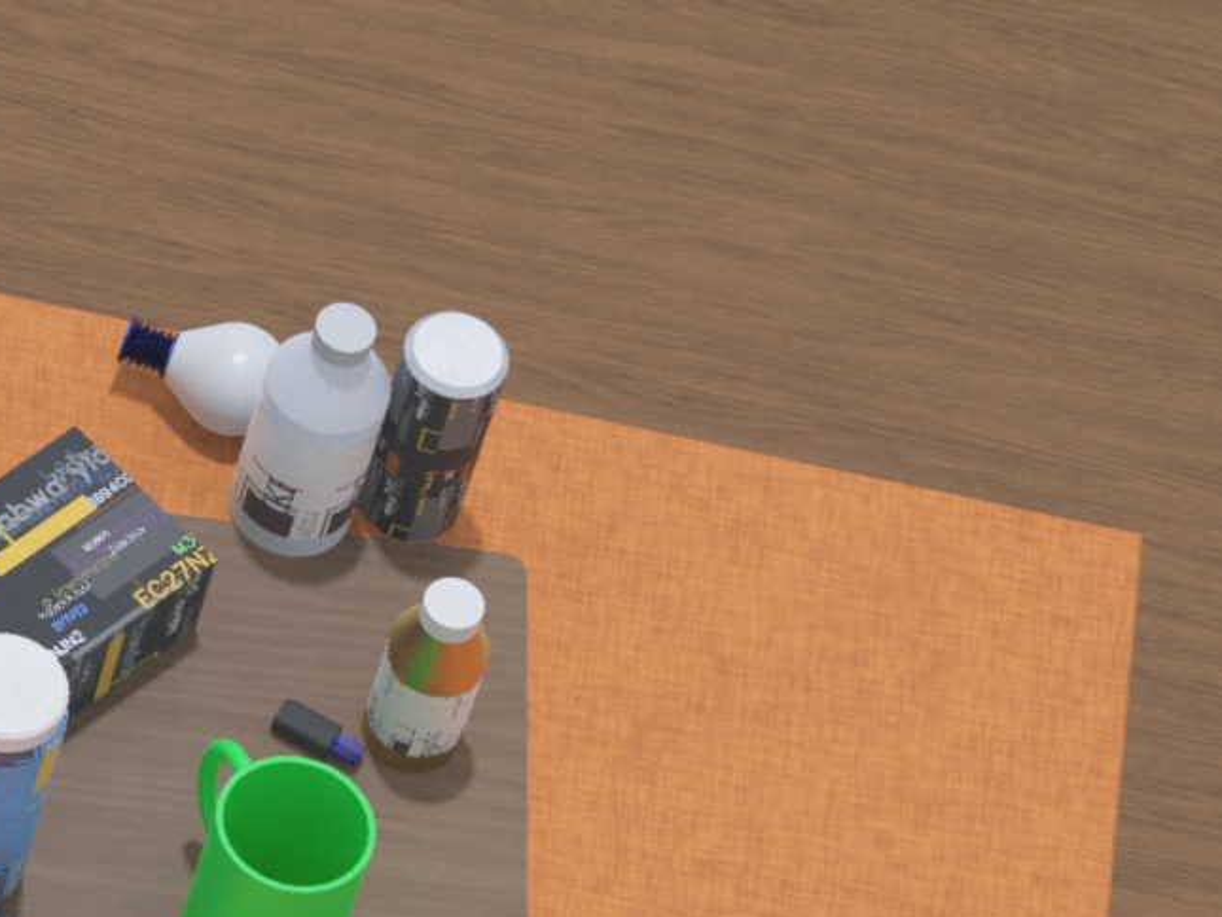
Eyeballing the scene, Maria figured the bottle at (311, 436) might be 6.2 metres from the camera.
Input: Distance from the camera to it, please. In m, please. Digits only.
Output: 4.85
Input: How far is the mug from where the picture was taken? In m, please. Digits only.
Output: 4.81
